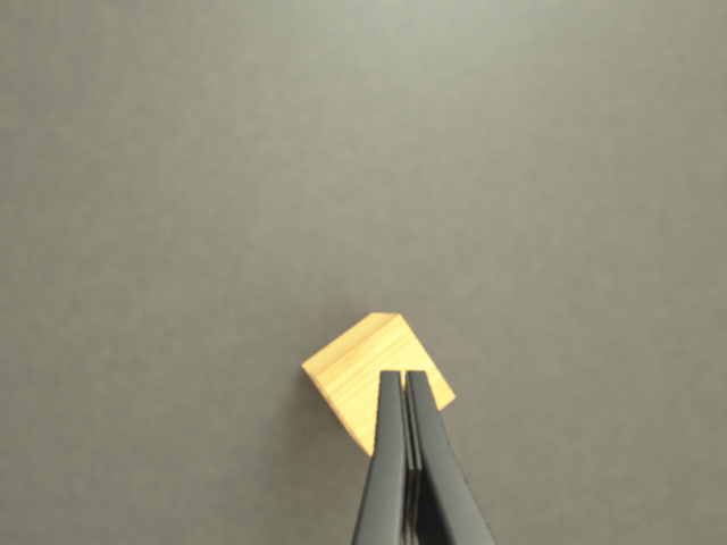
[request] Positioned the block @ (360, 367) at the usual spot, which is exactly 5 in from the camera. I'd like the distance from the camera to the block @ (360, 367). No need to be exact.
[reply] The range from the camera to the block @ (360, 367) is 5 in.
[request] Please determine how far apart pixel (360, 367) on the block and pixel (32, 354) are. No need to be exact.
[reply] The straight-line distance between pixel (360, 367) on the block and pixel (32, 354) is 4 in.
